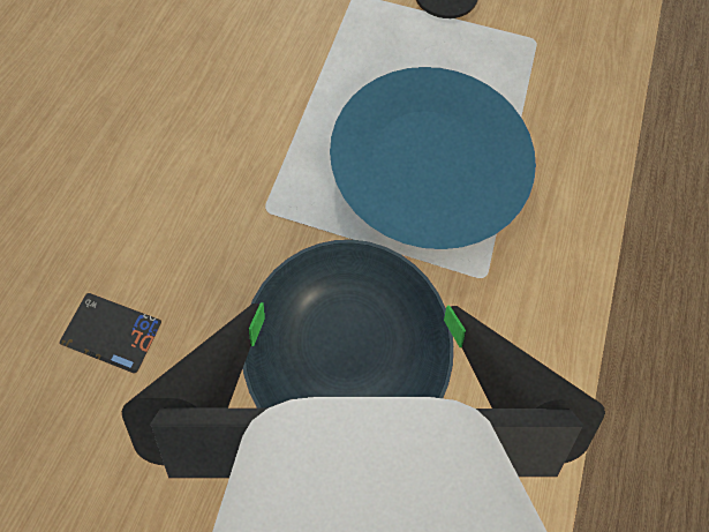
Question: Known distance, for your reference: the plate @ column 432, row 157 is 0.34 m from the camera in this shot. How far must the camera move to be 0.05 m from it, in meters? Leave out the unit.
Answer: 0.29

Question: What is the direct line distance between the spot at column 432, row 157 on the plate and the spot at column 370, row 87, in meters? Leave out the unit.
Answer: 0.11

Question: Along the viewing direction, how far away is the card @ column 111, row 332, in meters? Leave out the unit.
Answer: 0.29

